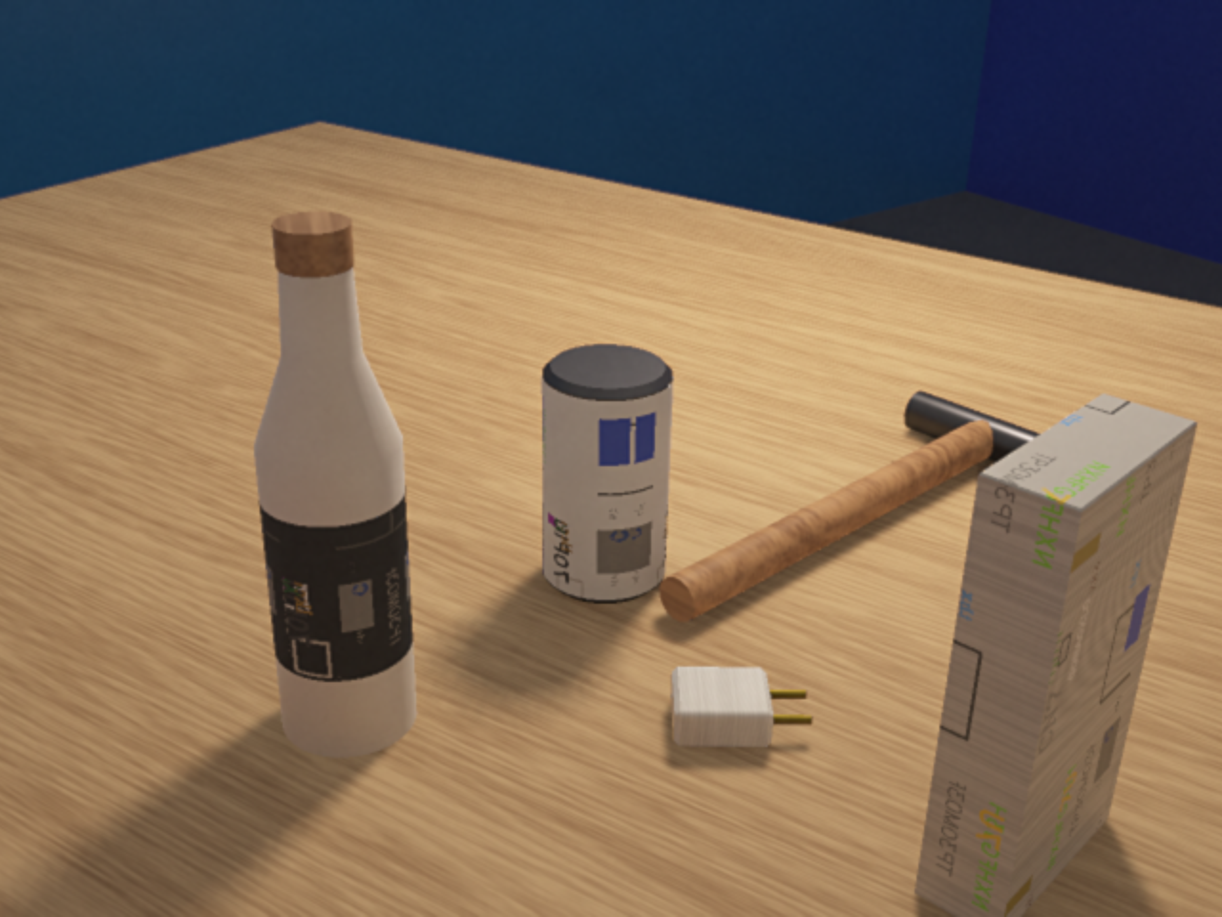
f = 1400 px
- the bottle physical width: 5.7 centimetres
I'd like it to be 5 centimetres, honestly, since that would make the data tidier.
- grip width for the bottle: 5.7 centimetres
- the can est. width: 6.3 centimetres
